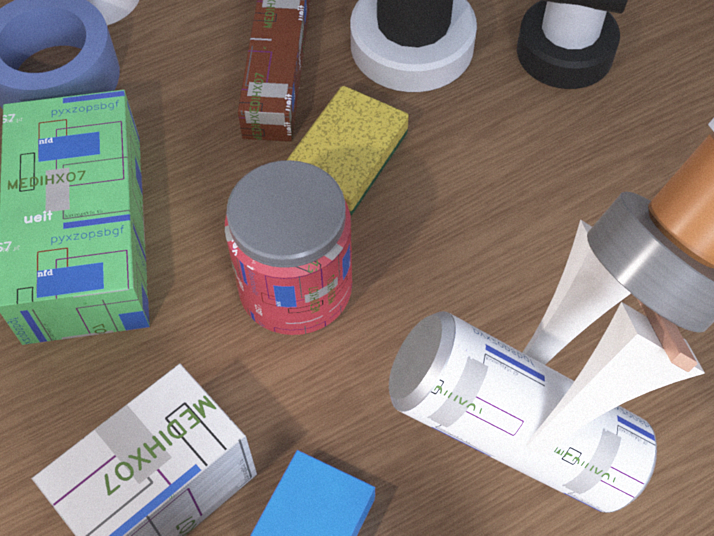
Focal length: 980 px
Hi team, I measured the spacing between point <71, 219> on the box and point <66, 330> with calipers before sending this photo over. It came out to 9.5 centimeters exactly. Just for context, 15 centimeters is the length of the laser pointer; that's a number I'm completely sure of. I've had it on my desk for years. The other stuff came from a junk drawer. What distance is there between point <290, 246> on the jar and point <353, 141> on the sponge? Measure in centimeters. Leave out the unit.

20.8

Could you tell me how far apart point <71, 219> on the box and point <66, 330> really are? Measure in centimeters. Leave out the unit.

9.5

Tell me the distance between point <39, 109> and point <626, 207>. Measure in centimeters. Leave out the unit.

59

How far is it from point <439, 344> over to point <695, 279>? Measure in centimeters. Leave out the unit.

13.2

